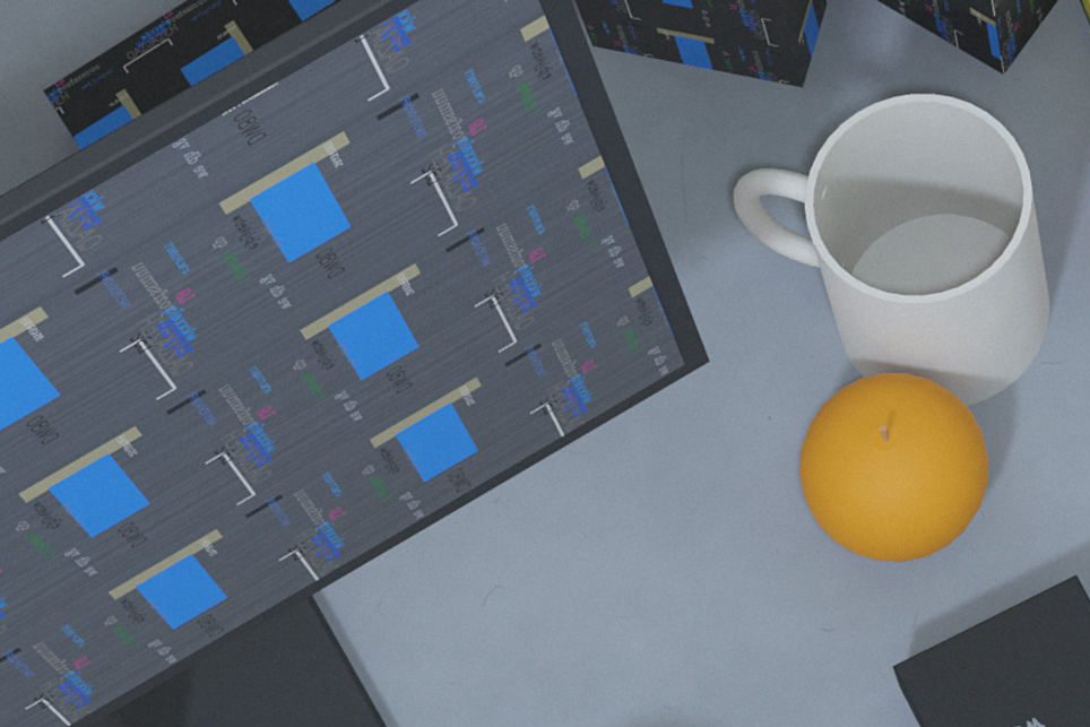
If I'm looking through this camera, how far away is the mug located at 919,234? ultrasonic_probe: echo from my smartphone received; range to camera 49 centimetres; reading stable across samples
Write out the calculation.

Real size ≈ 9.3 cm
Edge pixels: (833, 313), (1026, 164)
Size in pixels = √((1026 − 833)² + (313 − 164)²) = 244 px
Focal length ≈ 4010 px
Depth = focal length × real size / size in pixels = 4010 × 9.3 / 244 = 152.8 cm
